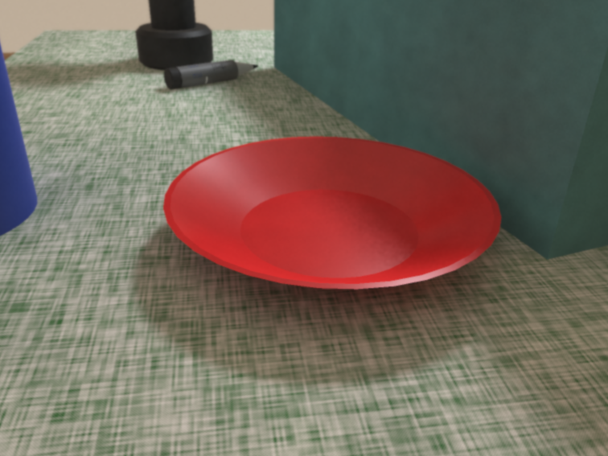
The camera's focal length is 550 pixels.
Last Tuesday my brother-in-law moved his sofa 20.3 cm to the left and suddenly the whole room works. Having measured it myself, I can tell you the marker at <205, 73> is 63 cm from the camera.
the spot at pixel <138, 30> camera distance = 69.2 cm.
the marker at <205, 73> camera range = 63 cm.
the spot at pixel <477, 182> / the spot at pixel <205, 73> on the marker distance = 38.4 cm.
